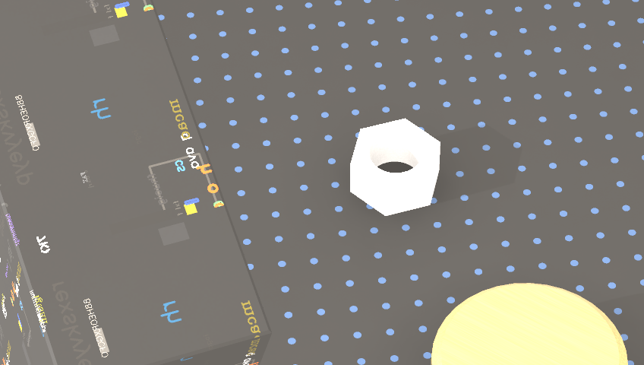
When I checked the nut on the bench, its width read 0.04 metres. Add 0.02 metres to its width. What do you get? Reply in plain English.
That would be 0.06 metres.

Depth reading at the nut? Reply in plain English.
The depth is 1.21 metres.

